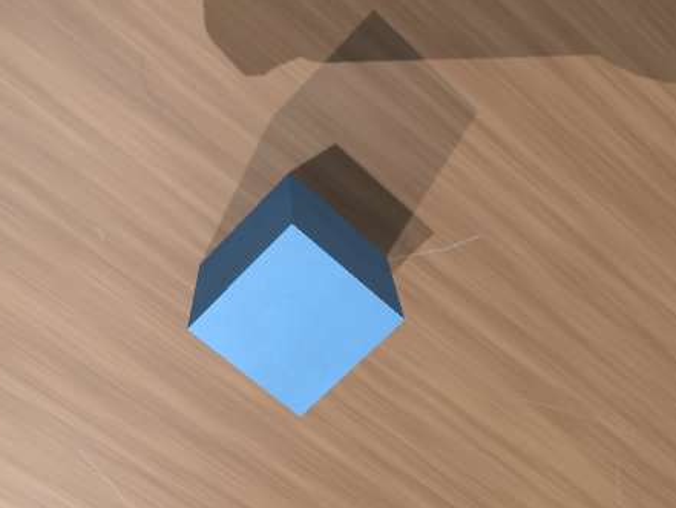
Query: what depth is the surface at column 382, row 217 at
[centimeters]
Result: roughly 24.9cm
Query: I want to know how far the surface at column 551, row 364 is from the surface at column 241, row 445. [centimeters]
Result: roughly 9.9cm
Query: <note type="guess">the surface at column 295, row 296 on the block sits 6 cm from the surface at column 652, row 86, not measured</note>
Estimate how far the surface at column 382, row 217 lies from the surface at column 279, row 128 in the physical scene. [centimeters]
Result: roughly 3.9cm
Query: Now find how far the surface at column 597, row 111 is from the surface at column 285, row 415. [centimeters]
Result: roughly 12.9cm
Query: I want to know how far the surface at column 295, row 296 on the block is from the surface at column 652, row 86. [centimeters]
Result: roughly 11.3cm
